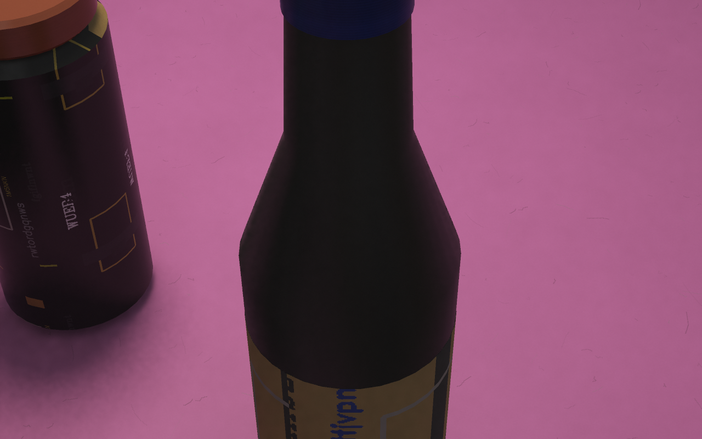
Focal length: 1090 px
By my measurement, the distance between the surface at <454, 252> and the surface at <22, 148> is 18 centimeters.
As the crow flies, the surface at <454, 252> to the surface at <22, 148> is 18 centimeters.
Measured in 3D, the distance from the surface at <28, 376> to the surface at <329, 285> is 22 centimeters.
